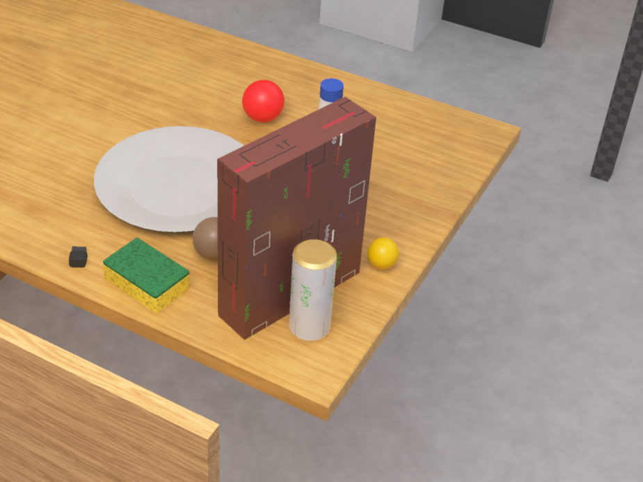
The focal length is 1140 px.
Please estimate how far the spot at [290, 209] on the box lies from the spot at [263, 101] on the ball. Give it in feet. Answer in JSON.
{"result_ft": 1.4}
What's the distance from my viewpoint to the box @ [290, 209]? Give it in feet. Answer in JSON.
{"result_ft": 4.5}
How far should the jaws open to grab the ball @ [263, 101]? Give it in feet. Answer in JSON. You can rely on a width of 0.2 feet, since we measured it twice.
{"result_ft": 0.2}
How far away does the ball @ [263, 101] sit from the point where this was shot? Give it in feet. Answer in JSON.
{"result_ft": 5.5}
